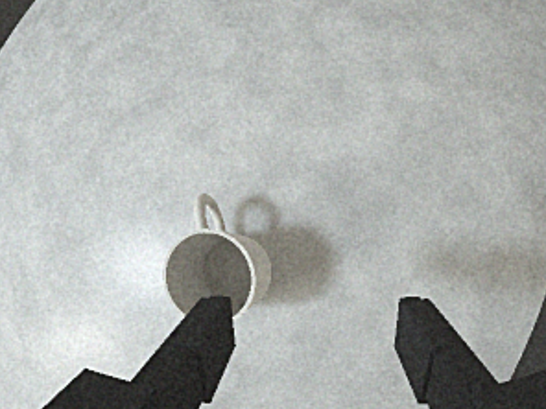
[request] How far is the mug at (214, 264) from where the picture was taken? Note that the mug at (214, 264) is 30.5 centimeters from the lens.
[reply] 30.5 centimeters
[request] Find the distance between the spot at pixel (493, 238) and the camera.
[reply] 27.4 centimeters
